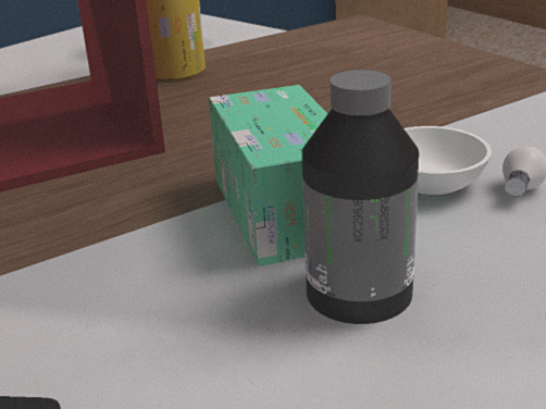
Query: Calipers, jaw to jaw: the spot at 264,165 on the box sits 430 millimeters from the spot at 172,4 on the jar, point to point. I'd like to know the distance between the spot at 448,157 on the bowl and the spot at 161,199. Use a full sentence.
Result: The Euclidean distance from the spot at 448,157 on the bowl to the spot at 161,199 measures 260 millimeters.
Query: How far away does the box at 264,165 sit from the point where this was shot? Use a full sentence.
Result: The camera is separated from the box at 264,165 by 518 millimeters.
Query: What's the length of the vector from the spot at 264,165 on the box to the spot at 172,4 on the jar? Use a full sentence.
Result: Taking depth into account, the spot at 264,165 on the box and the spot at 172,4 on the jar are 430 millimeters apart.
